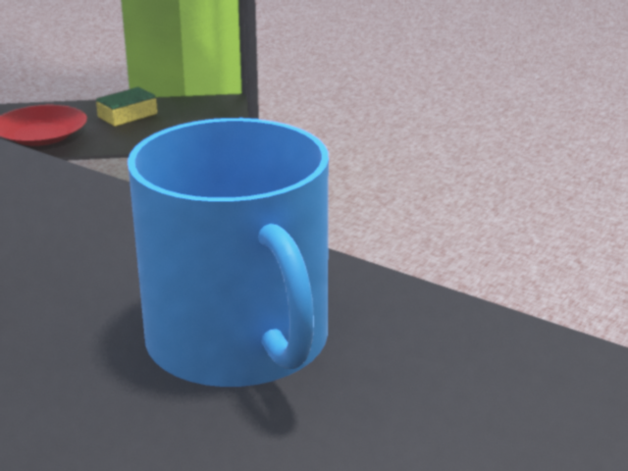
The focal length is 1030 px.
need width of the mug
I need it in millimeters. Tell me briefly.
About 85 millimeters across.
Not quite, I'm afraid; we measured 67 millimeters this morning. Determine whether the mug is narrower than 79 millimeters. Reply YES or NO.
YES
